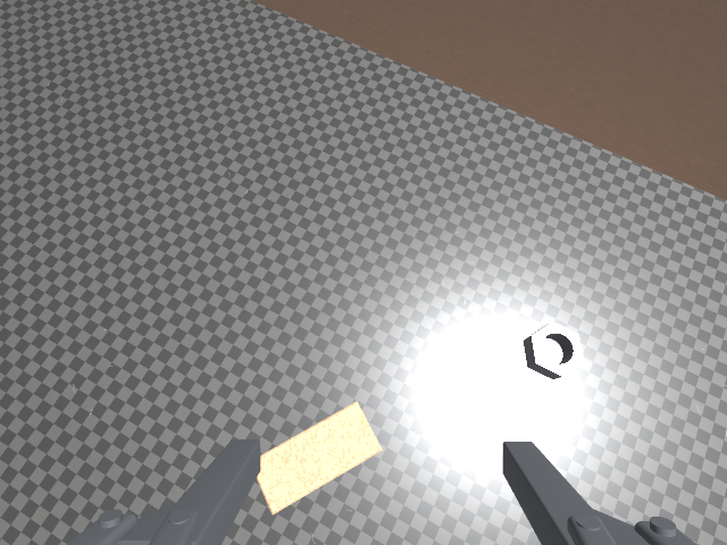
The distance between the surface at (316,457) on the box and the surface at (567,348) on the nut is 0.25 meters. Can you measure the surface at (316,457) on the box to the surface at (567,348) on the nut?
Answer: 0.25 meters.
